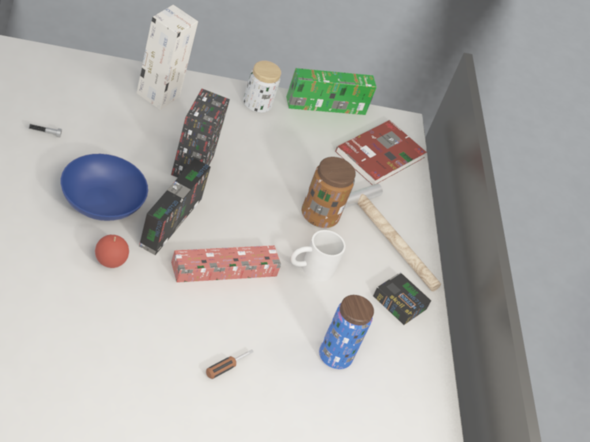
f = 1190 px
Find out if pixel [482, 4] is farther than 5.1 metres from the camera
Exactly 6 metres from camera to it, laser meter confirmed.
Yes.
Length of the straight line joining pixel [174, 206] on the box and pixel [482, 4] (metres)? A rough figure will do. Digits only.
3.6
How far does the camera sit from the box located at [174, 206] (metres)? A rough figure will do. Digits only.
2.8
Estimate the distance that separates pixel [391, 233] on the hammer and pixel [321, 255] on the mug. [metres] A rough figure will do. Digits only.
0.3
